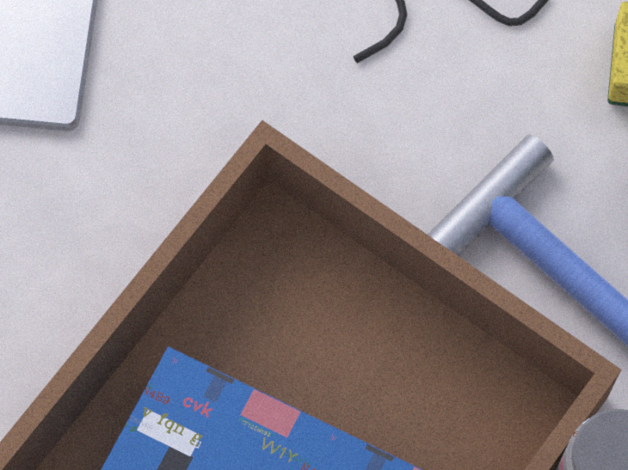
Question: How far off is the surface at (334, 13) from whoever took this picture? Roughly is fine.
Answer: 1.6 metres.

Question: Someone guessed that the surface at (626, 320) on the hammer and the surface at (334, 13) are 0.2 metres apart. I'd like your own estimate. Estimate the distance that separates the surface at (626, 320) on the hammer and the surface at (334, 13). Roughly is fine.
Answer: My estimate is 0.3 metres.

